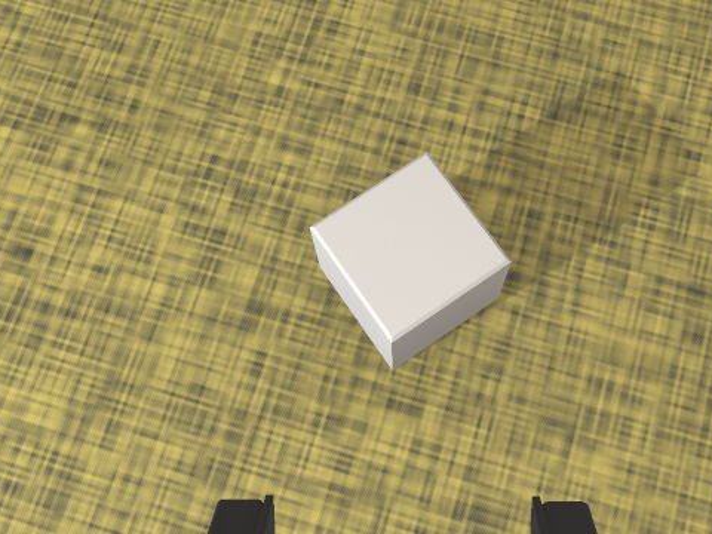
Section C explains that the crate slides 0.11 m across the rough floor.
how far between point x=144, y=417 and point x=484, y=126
0.124 m
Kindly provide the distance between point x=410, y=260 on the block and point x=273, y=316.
0.051 m
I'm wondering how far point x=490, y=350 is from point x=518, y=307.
0.014 m
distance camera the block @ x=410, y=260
0.225 m
